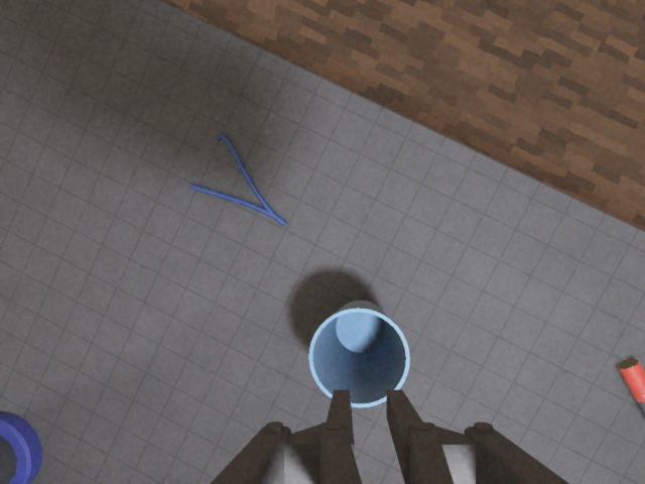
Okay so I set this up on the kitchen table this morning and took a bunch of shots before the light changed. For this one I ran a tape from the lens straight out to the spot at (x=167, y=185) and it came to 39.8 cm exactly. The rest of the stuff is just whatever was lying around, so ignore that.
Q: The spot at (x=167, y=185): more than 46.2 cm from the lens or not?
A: no
